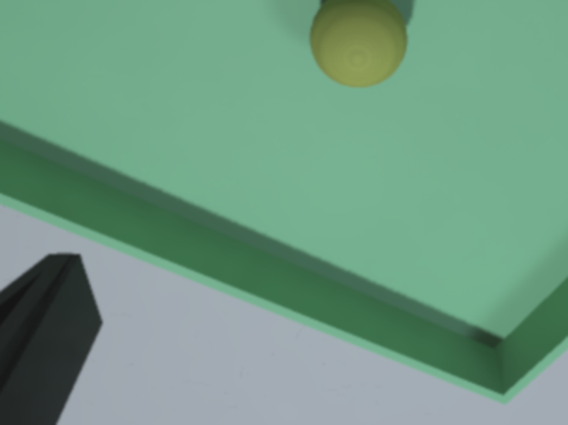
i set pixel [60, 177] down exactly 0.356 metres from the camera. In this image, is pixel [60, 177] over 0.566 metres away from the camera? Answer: no
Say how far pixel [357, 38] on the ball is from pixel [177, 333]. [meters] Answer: 0.263 metres
